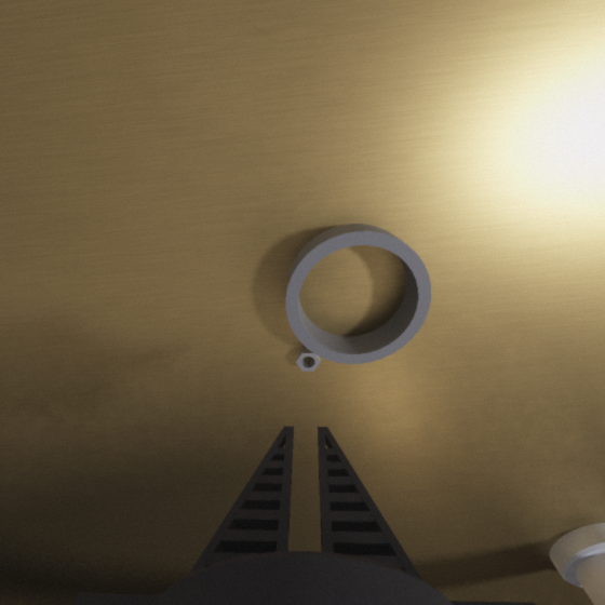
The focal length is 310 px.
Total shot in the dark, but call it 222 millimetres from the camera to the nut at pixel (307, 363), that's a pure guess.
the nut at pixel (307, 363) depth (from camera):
238 millimetres
